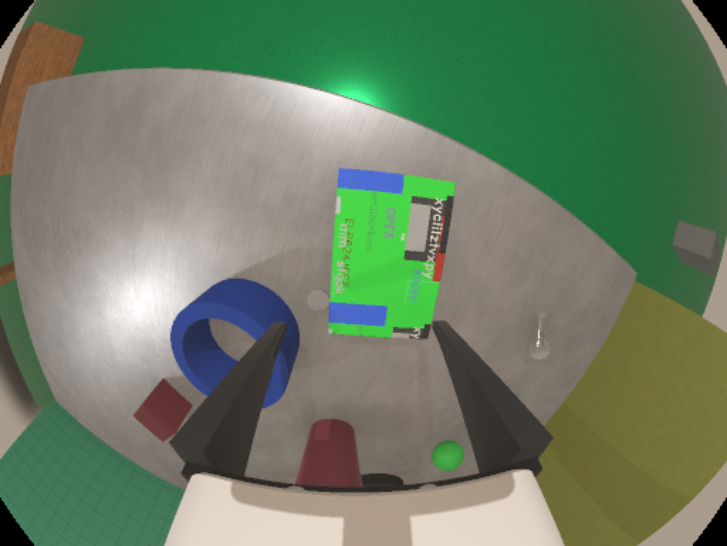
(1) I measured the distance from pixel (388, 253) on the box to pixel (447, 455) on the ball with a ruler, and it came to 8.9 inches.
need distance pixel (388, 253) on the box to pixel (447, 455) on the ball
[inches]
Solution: 8.9
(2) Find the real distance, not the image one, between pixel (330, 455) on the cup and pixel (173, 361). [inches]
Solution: 7
